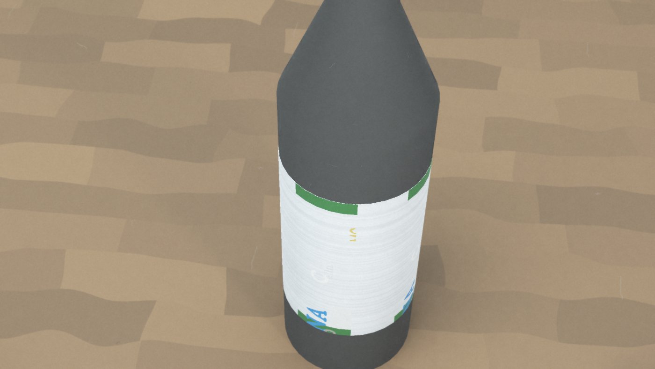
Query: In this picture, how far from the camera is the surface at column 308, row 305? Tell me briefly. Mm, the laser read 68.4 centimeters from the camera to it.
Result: 68.4 centimeters from the camera.
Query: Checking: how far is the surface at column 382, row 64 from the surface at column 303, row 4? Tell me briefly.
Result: Straight line: 52.8 centimeters.
